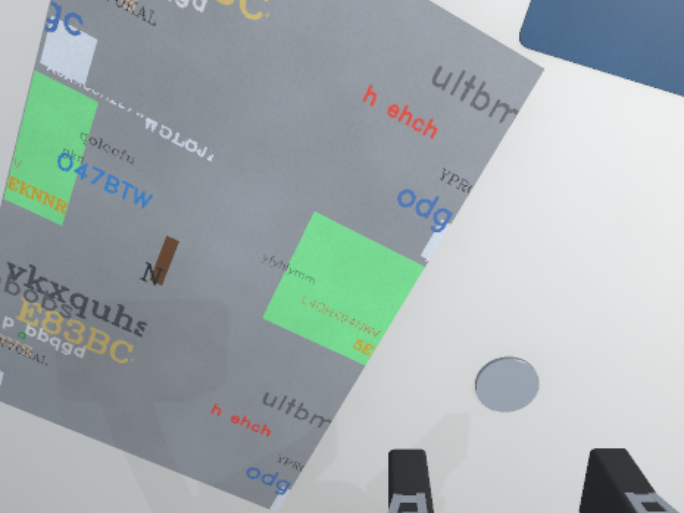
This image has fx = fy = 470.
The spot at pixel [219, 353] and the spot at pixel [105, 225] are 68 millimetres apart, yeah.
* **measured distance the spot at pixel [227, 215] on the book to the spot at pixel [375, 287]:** 64 millimetres
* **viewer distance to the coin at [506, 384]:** 207 millimetres
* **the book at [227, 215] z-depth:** 182 millimetres
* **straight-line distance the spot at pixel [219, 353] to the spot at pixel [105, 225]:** 68 millimetres
